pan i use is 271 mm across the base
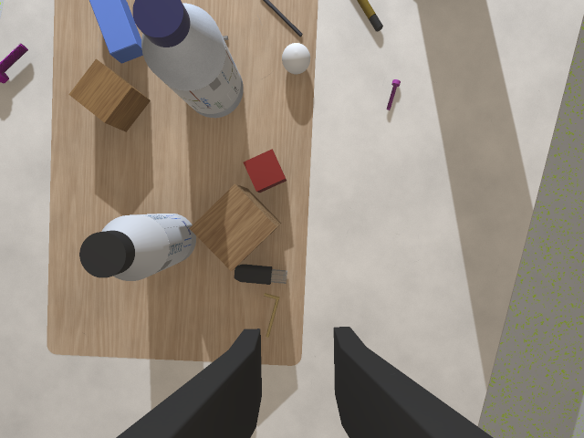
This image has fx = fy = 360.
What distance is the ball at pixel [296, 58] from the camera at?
I'd estimate 319 mm.
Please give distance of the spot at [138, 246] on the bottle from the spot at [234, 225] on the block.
Straight line: 72 mm.
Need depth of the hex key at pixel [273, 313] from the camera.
Estimated at 350 mm.
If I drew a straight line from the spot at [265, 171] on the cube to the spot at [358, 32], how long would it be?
My estimate is 164 mm.
